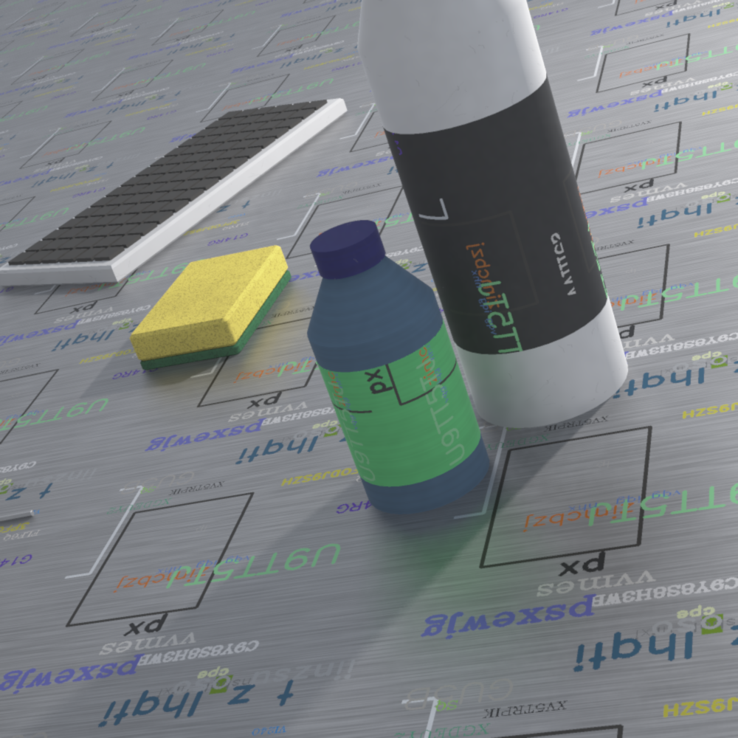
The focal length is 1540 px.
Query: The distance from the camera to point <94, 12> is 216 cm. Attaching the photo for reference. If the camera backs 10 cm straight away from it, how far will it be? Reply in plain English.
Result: It works out to 226 cm.
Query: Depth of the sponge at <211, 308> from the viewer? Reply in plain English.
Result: The camera is 91.5 cm from the sponge at <211, 308>.
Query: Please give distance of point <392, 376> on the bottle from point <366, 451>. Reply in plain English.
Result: I get 4.2 cm.
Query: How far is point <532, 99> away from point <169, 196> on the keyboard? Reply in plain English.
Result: 56.3 cm
